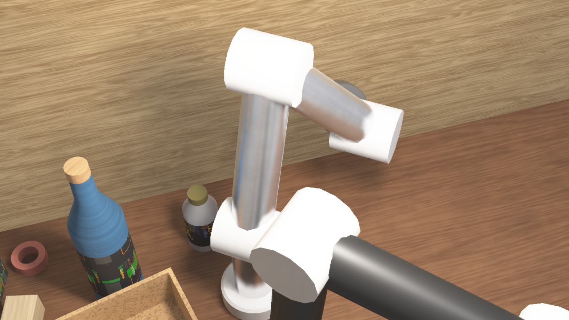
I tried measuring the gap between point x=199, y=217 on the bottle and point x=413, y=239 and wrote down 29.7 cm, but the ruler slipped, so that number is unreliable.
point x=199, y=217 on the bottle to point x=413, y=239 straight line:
34.7 cm
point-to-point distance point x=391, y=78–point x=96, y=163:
63.5 cm
